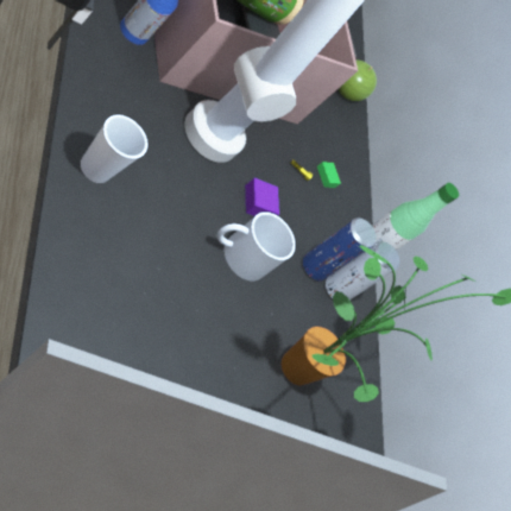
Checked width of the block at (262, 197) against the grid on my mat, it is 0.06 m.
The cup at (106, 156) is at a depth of 1.82 m.
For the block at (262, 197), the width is 0.06 m.
